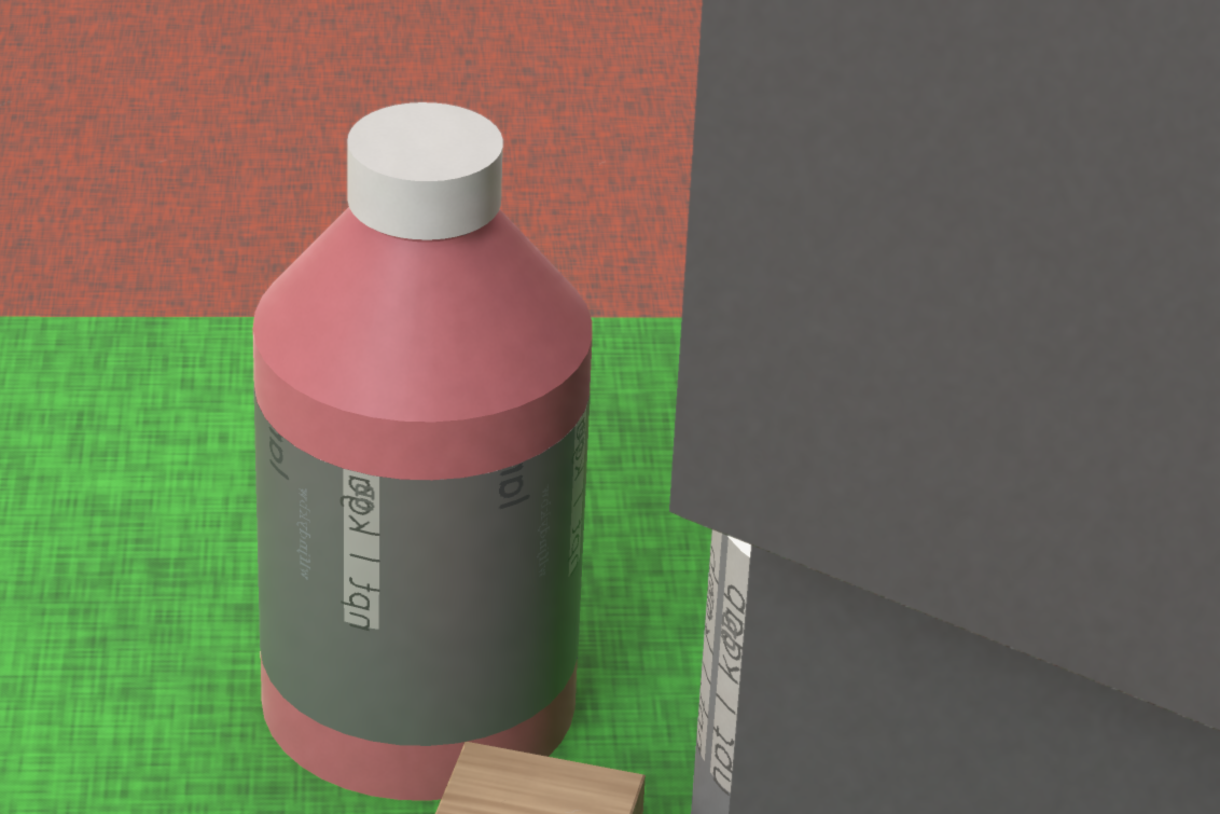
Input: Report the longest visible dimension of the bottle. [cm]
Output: 14.7 centimeters
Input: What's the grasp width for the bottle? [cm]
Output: 6.6 centimeters
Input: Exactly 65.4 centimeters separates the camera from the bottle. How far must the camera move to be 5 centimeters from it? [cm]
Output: 60.4 centimeters
